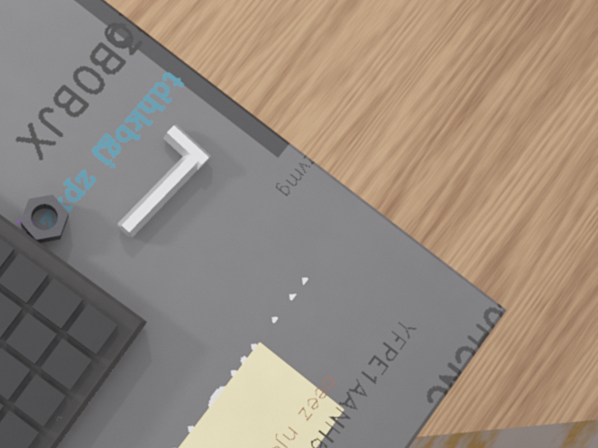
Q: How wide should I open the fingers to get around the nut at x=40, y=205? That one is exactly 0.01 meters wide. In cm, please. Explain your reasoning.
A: True size ≈ 1.0 cm (given)
No estimate is needed, so the answer is 1.0 cm.
